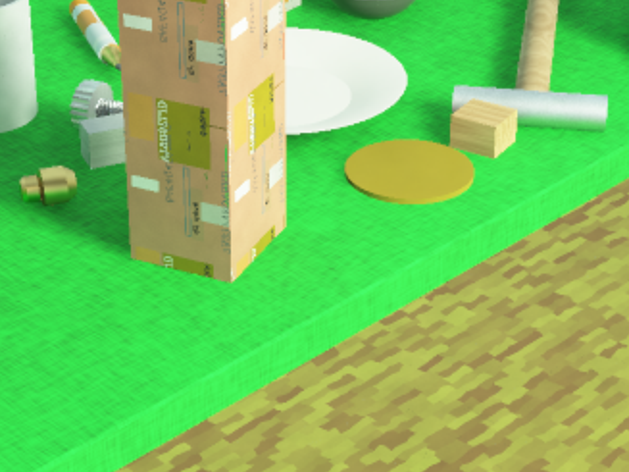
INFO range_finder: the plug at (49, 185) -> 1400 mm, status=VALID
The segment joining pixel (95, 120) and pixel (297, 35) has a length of 274 mm.
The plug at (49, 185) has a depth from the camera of 1400 mm.
